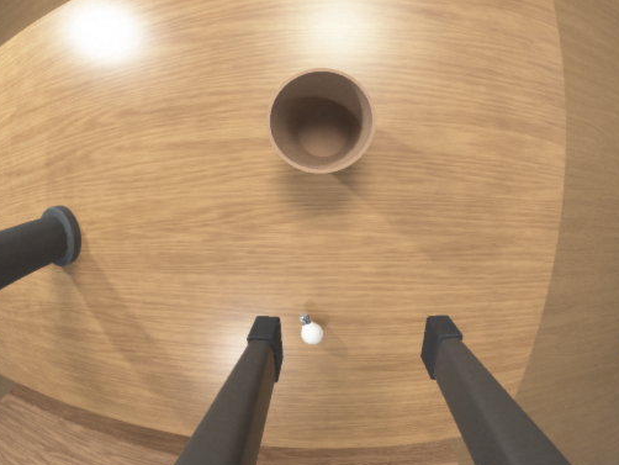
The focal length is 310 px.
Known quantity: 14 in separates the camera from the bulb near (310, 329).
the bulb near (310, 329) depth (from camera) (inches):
14
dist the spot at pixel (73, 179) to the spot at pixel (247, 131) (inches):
11
